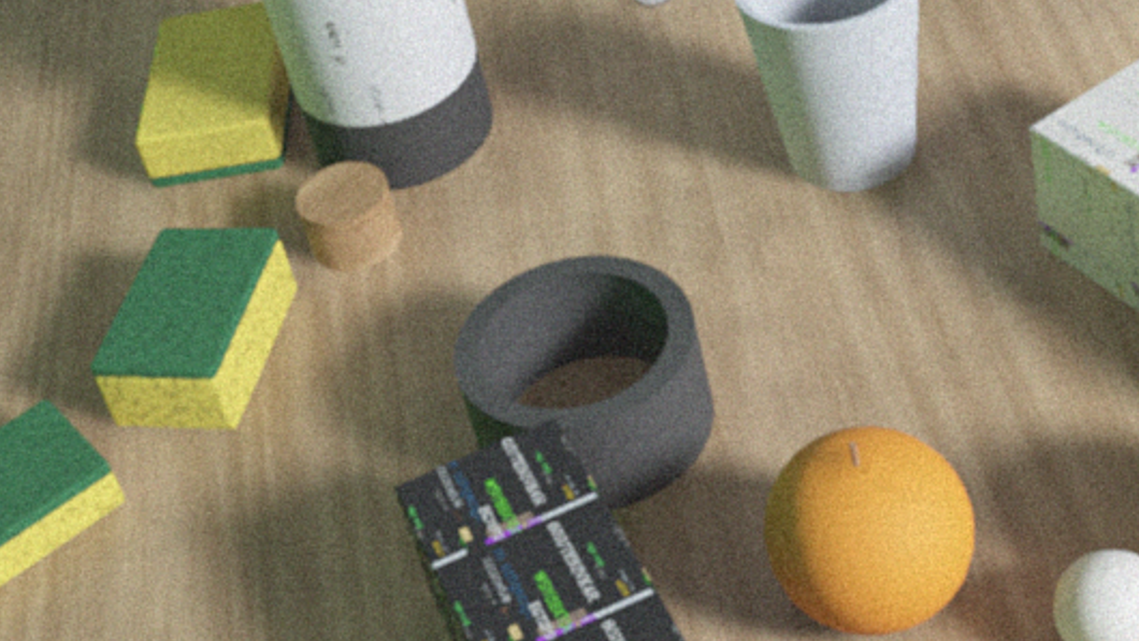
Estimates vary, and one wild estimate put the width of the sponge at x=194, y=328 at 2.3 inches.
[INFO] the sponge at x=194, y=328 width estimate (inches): 2.6
